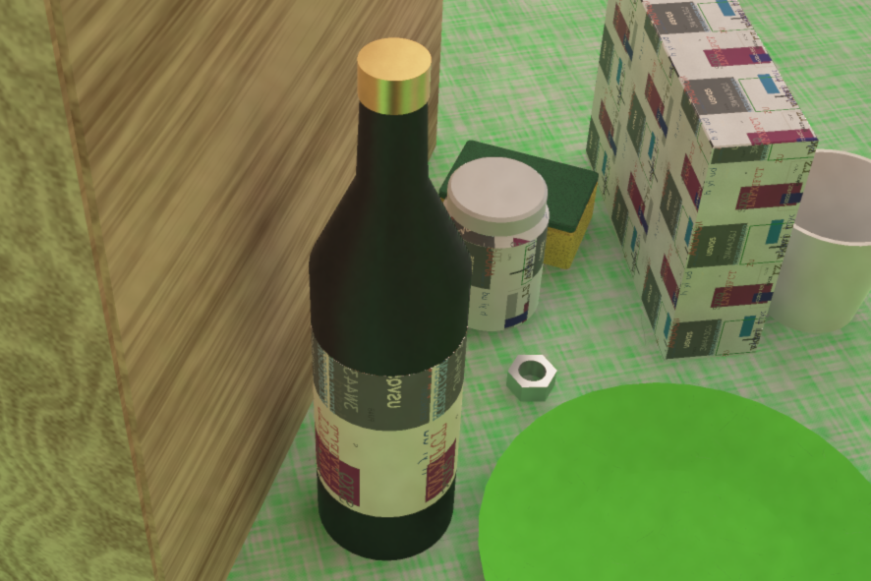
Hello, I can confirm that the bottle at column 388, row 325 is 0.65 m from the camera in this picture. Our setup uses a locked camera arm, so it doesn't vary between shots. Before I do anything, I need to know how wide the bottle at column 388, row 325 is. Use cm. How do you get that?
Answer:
Depth = 65.0 cm (your figure)
Endpoints: (310, 299), (469, 299)
Size in pixels = 469 − 310 = 159 px
Focal length ≈ 1330 px
Actual size = depth × size in pixels ÷ focal length = 65.0 × 159 ÷ 1330 = 7.8 cm
